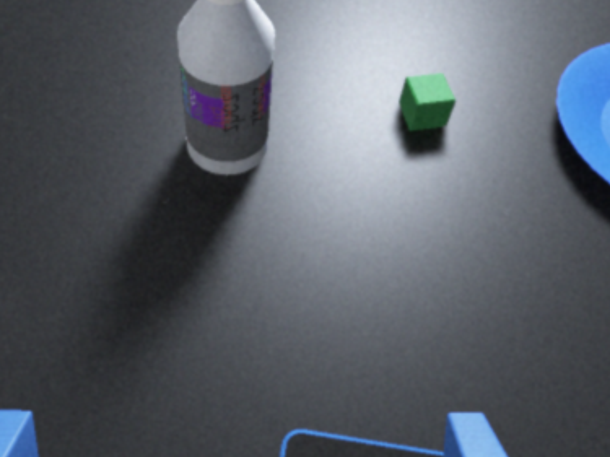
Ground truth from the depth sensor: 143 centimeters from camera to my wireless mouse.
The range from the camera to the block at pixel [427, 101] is 52 centimeters.
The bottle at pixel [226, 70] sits 41 centimeters from the camera.
